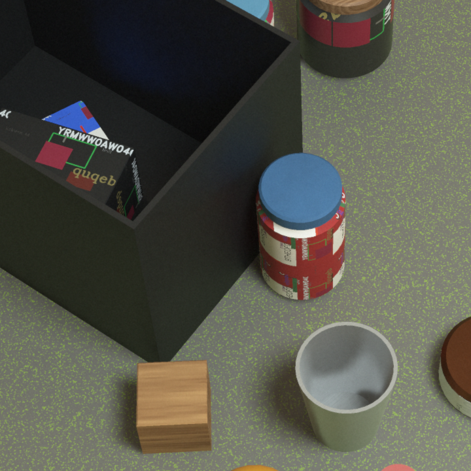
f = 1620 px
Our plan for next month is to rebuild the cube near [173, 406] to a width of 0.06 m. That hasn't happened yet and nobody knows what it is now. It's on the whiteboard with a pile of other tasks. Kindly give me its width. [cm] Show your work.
Depth: about 123.8 cm
Endpoints: (136, 408), (210, 405)
Size in the image = sqrt((210 - 136)^2 + (408 - 405)^2) = 74 px
True size = depth * size in the image / focal length = 123.8 * 74 / 1620 = 5.7 cm
